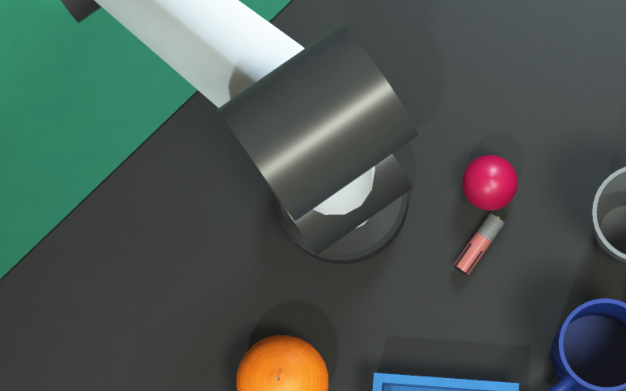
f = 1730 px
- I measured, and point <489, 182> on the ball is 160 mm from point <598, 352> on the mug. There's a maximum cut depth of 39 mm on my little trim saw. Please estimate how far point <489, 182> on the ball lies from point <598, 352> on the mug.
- 160 mm
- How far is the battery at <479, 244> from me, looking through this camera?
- 1386 mm
